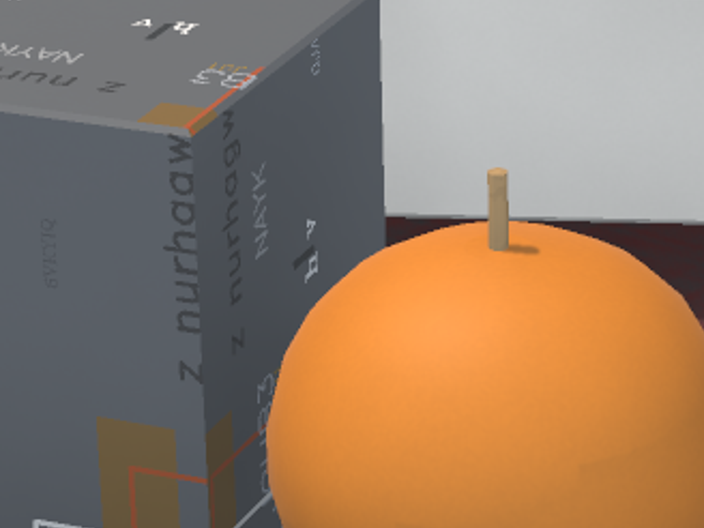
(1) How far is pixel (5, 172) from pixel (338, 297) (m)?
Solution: 0.049 m
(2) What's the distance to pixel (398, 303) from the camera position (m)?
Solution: 0.477 m
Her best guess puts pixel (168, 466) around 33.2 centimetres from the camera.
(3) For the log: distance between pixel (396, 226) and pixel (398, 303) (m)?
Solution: 0.158 m
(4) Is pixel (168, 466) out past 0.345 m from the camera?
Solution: Yes
